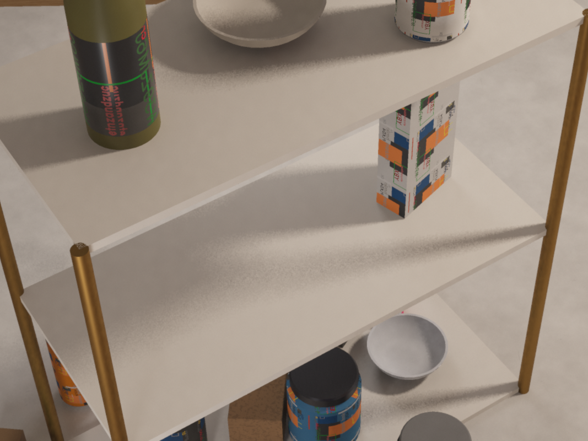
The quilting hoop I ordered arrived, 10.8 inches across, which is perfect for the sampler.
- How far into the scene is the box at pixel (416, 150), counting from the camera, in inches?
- 52.4 inches
